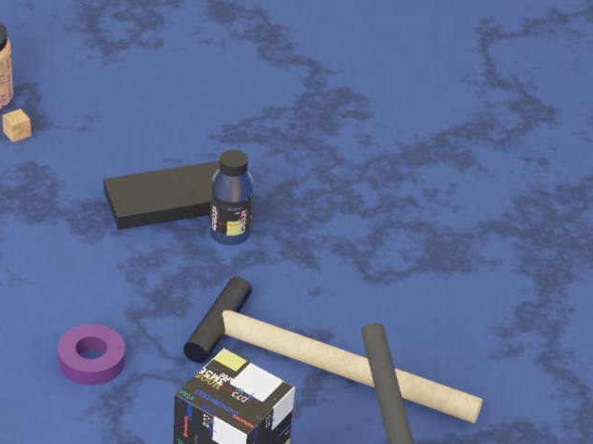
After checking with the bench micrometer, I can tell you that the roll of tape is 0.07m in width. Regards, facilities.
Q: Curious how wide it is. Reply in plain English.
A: 0.07m
